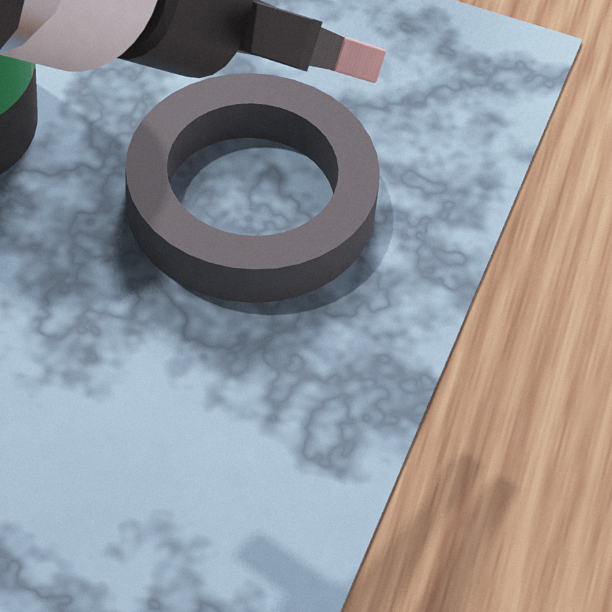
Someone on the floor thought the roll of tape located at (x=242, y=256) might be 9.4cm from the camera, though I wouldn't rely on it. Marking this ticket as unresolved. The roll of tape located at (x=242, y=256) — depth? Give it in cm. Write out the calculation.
Real size ≈ 11.1 cm
Edge pixels: (125, 188), (378, 188)
Size in pixels = 378 - 125 = 253 px
Focal length ≈ 2410 px
Depth = focal length × real size / size in pixels = 2410 × 11.1 / 253 = 105.7 cm
